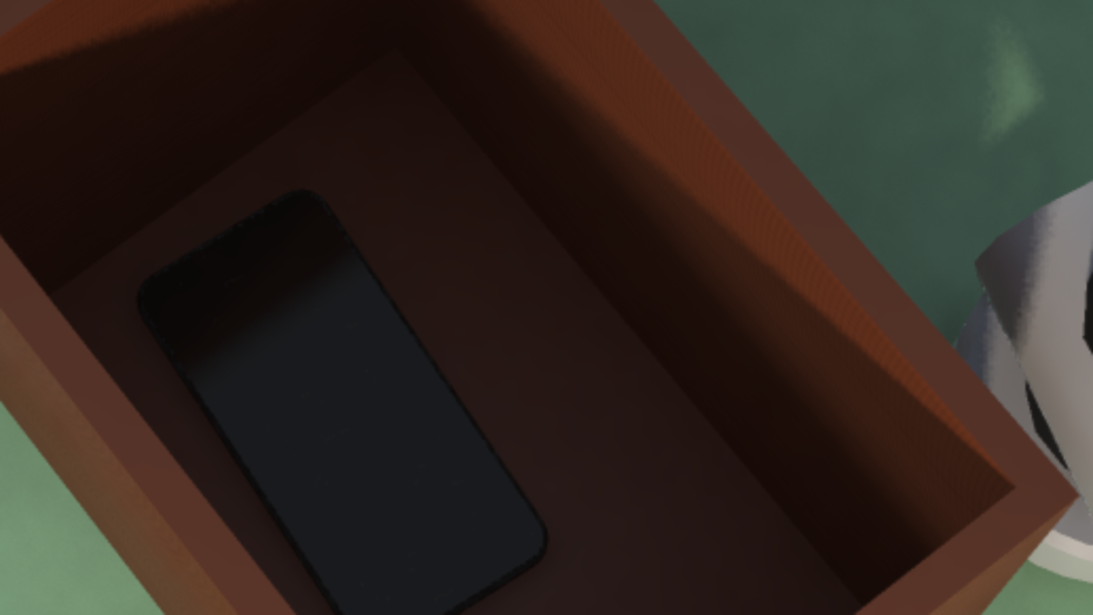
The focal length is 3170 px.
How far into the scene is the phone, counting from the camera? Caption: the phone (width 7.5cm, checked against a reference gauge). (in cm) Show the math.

Real span ≈ 7.5 cm (given)
Edges: (250, 481), (432, 362)
Apparent span = √((432 − 250)² + (481 − 362)²) = 217 px
Distance = focal length × real span / apparent span = 3170 × 7.5 / 217 = 109.6 cm
